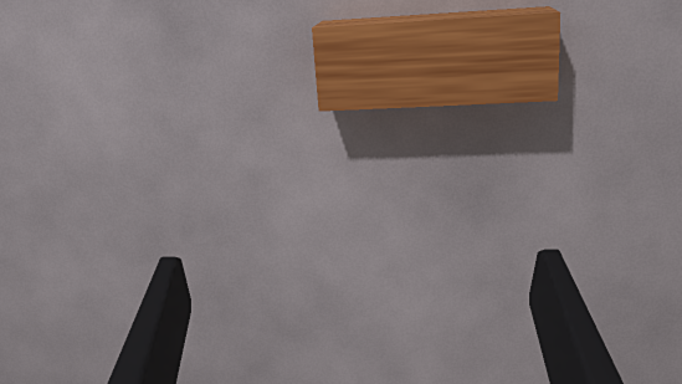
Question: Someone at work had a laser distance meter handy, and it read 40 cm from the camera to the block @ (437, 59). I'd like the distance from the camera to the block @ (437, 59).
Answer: 40 cm.

